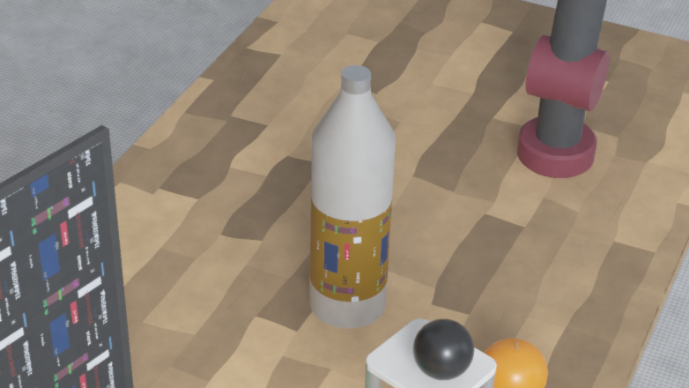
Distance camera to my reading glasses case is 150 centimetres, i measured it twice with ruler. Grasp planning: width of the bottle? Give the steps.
Distance from the camera ≈ 156.8 cm
Opposite edges: (311, 195), (391, 197)
Span in the image = √((391 − 311)² + (197 − 195)²) = 80 px
Focal length ≈ 1470 px
Actual span = distance from the camera × span in the image / focal length = 156.8 × 80 / 1470 = 8.5 cm
